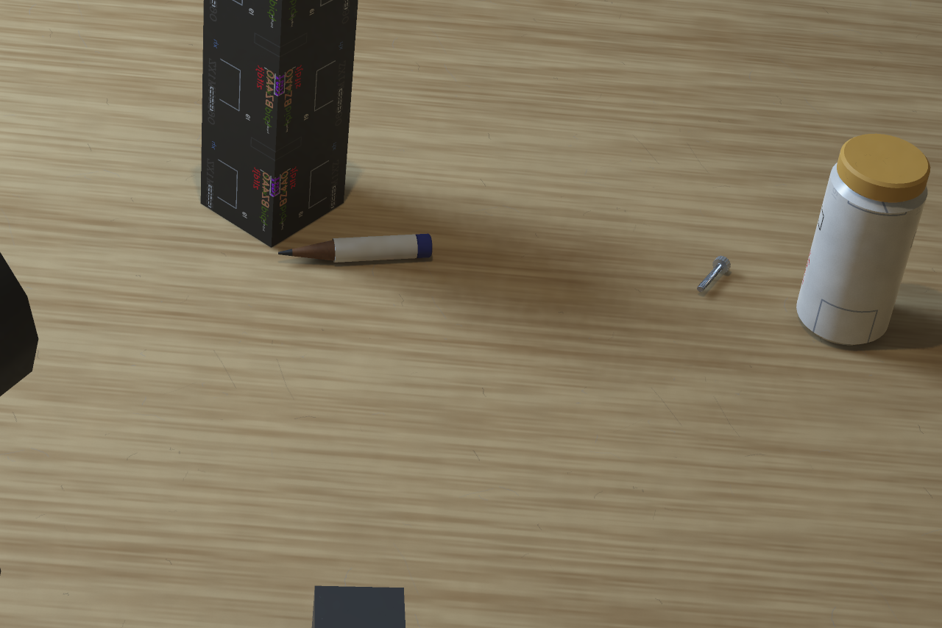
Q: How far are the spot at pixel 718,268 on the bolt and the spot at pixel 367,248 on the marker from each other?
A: around 0.8 ft
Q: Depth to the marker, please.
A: around 4.6 ft
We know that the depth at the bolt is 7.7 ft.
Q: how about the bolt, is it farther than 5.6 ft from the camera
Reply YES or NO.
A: YES
